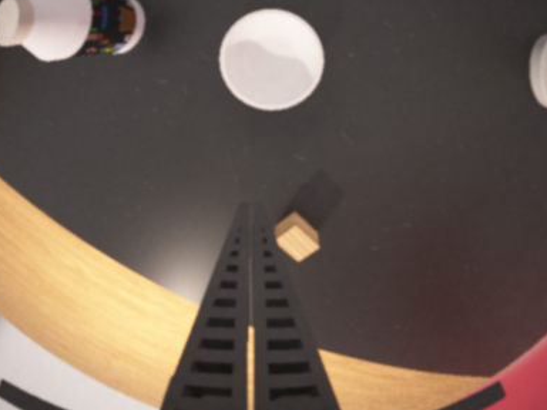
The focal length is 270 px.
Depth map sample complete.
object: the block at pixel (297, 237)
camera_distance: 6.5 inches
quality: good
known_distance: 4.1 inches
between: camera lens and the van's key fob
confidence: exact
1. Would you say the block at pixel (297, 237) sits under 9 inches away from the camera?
Yes
